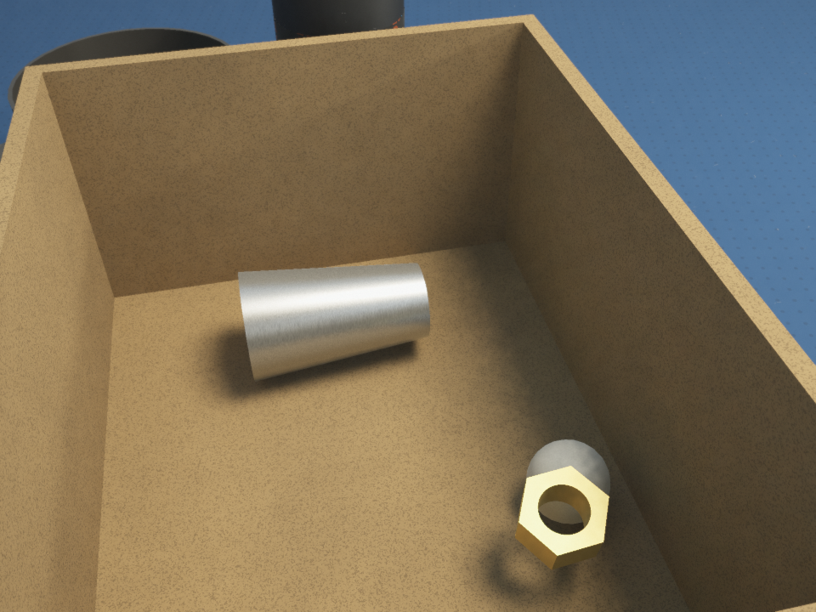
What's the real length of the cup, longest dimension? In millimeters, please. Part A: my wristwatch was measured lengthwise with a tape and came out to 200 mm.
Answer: 108 mm
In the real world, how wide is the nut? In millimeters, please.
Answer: 39 mm
